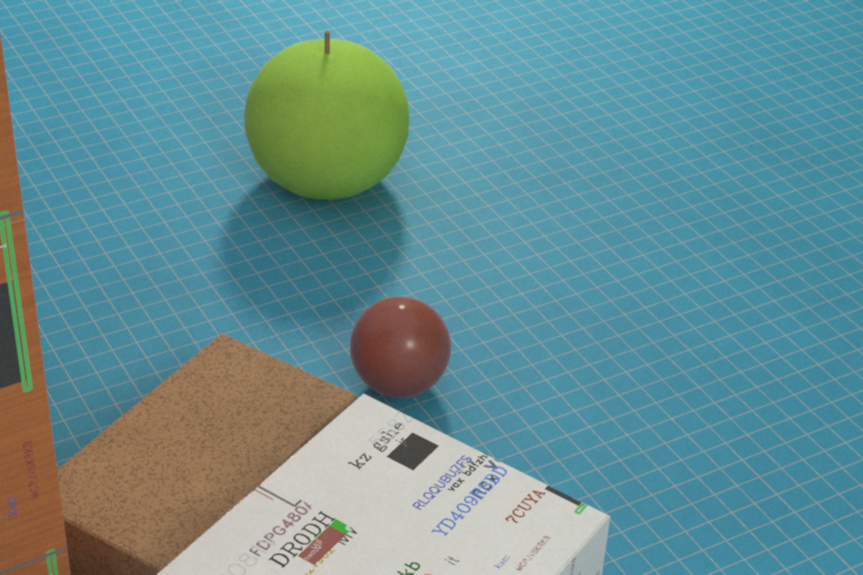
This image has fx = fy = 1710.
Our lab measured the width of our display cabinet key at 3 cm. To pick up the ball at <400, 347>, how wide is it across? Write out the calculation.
Distance ≈ 65.9 cm
Edge pixels: (350, 347), (450, 347)
Span in the image = 450 - 350 = 100 px
Real span = distance * span in the image / focal length = 65.9 * 100 / 1710 = 3.9 cm
